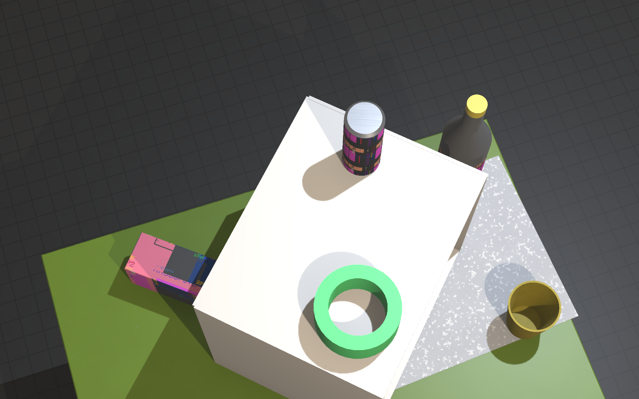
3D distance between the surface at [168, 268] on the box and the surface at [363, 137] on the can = 48cm
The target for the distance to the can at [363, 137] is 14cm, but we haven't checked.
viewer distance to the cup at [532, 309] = 179cm
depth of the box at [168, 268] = 174cm
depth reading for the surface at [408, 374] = 176cm
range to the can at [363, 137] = 141cm
